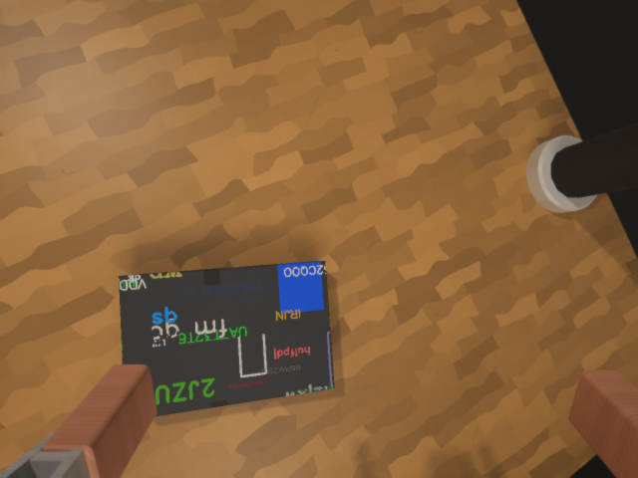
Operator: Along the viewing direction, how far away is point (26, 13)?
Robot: ~321 mm
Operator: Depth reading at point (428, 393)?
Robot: ~382 mm
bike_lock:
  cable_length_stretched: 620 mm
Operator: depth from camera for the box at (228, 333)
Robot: ~304 mm
